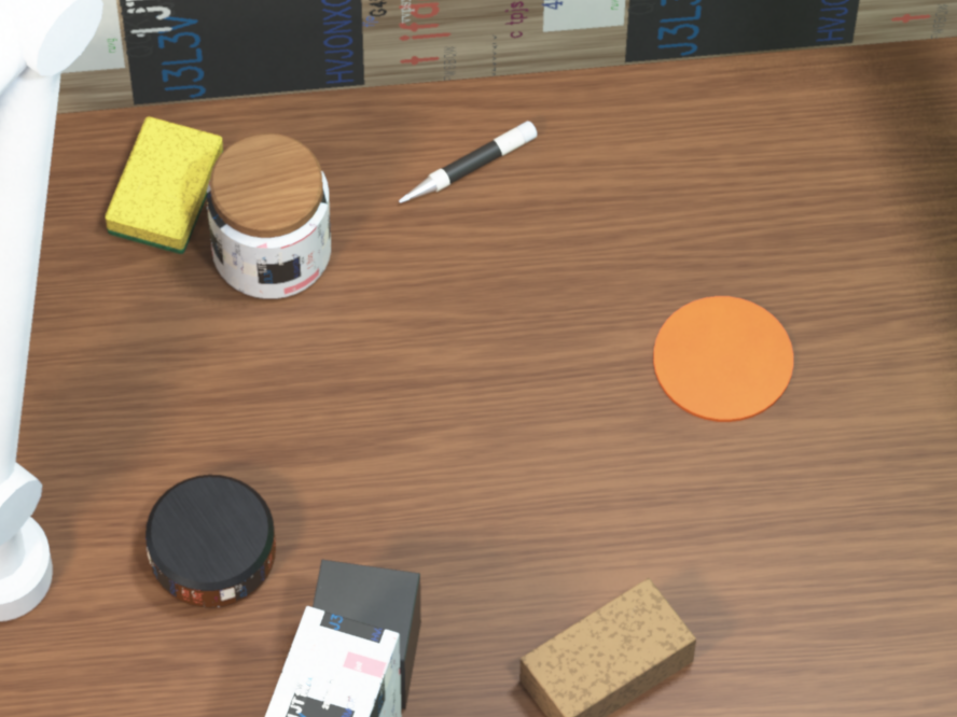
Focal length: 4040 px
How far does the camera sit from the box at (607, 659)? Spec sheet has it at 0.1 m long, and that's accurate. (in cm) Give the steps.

Real span = 10.0 cm (as stated)
Endpoints: (538, 703), (677, 615)
Apparent span = sqrt((677 - 538)**2 + (703 - 615)**2) = 165 px
Depth = focal length * real span / apparent span = 4040 * 10.0 / 165 = 244.8 cm
